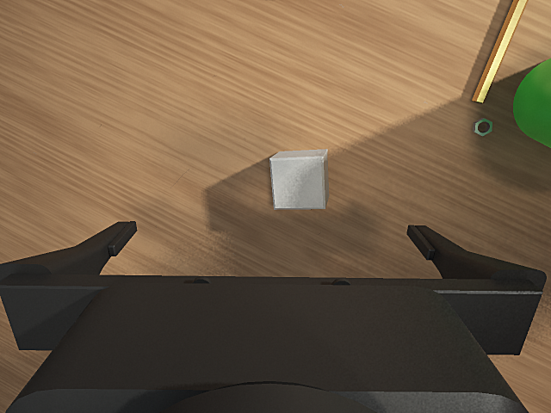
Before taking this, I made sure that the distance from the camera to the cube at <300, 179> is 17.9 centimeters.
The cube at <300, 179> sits 17.9 centimeters from the camera.
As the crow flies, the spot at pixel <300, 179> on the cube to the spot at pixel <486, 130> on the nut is 9.8 centimeters.
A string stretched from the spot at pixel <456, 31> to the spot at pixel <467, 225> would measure 10.1 centimeters.
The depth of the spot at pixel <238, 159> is 21.2 centimeters.
